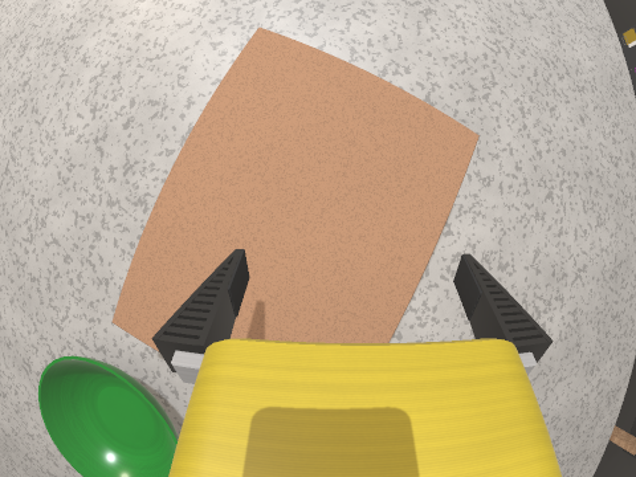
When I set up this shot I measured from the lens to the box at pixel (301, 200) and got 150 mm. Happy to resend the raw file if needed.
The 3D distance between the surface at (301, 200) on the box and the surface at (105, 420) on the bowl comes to 253 mm.
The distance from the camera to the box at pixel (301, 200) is 150 mm.
